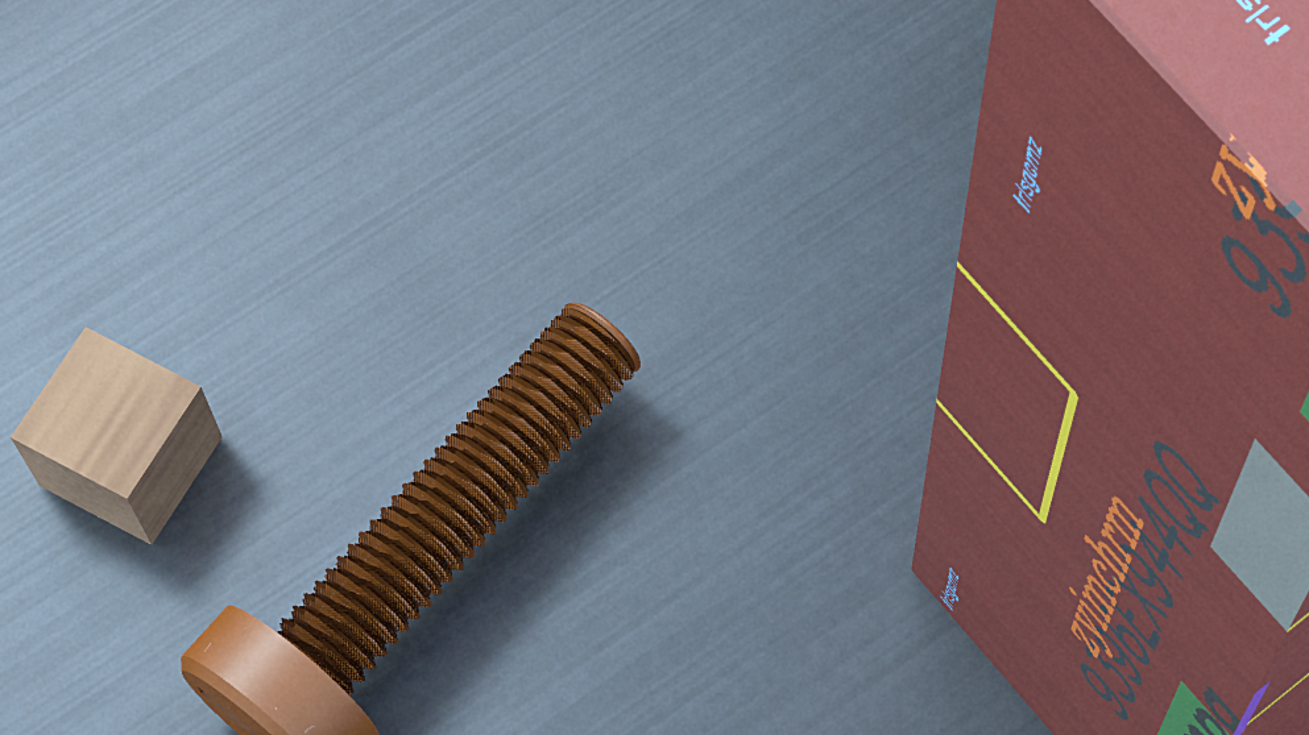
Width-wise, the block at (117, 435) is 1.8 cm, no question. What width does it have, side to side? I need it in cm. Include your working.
Actual size: about 1.8 cm, as given
Answer: 1.8 cm
